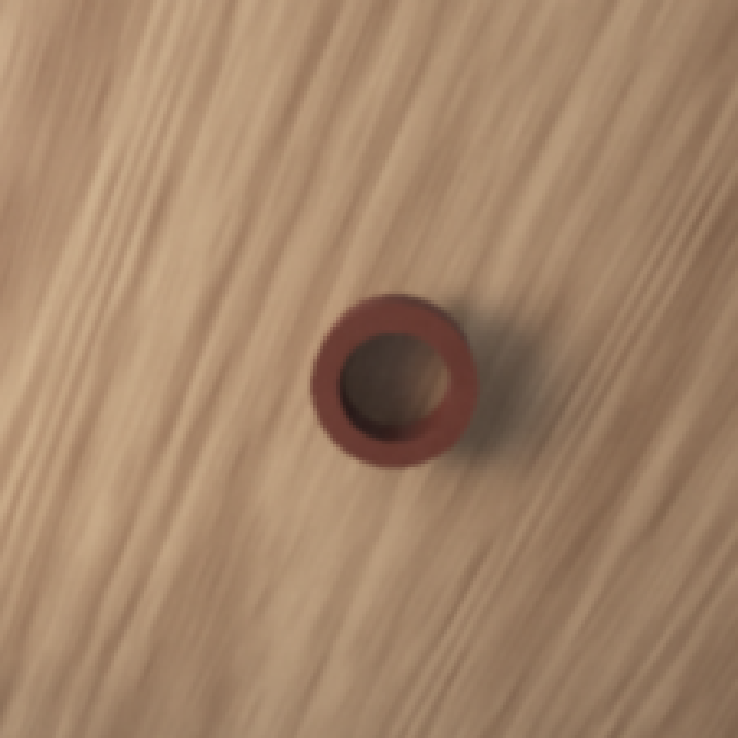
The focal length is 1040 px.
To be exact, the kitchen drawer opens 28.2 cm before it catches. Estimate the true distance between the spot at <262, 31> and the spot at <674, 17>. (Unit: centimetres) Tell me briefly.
Around 10.9 cm.

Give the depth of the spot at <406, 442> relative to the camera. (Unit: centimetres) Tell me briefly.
The spot at <406, 442> sits about 30.1 cm away.

